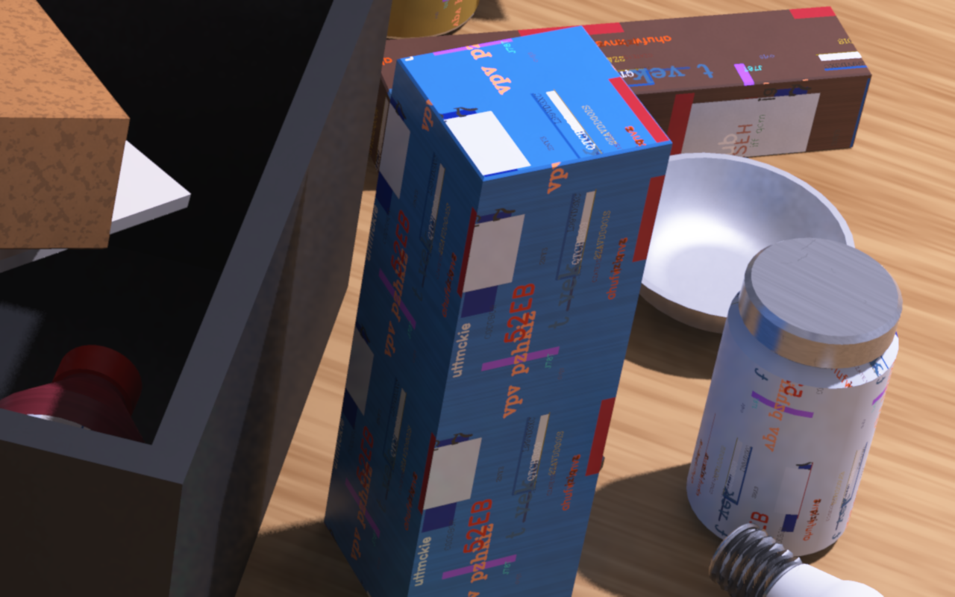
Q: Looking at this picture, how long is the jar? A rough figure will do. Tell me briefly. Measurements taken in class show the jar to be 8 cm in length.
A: 8 cm.
